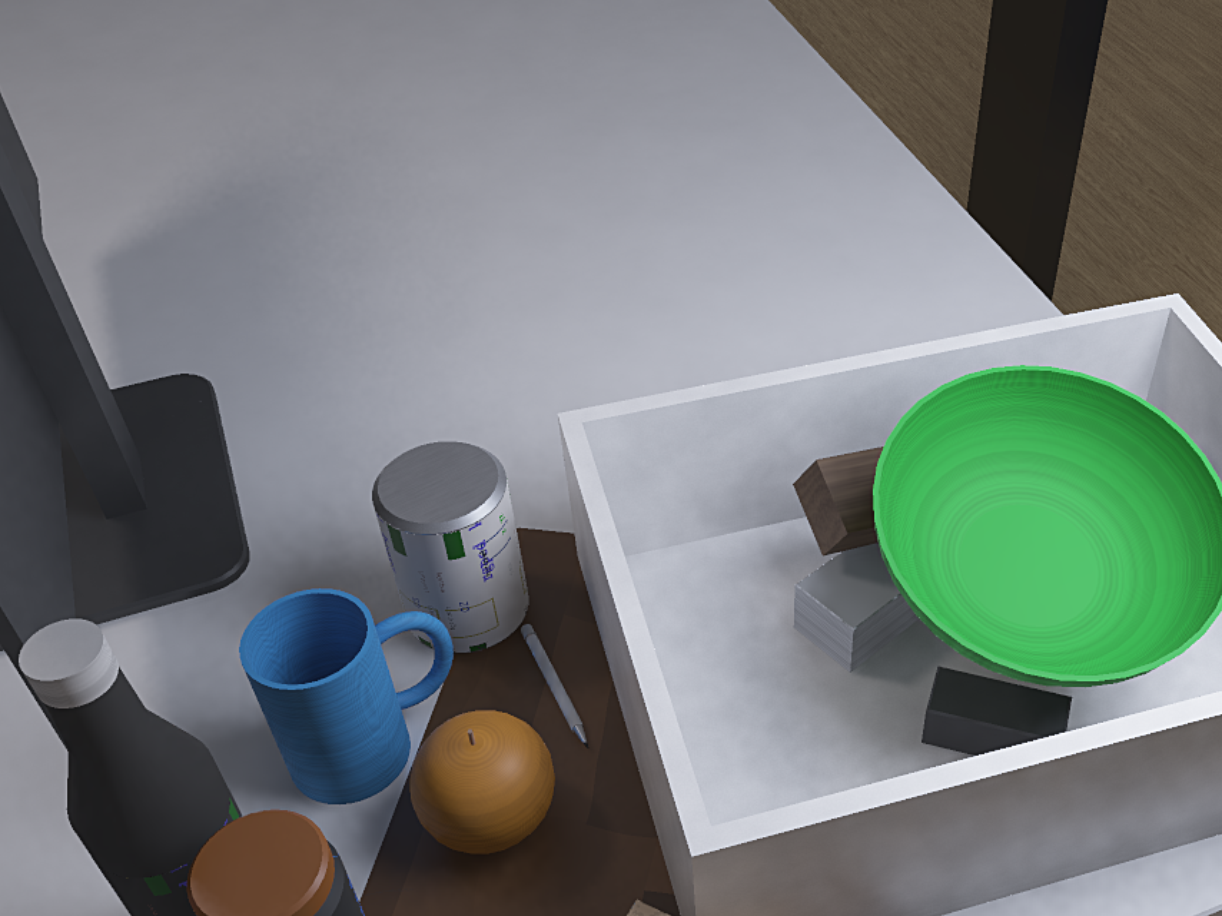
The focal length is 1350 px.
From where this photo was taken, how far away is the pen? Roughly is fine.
approximately 78 centimeters
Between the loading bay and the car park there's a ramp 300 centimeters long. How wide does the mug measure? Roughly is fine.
approximately 10 centimeters
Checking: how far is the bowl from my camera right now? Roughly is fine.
approximately 76 centimeters
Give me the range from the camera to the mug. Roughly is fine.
approximately 68 centimeters
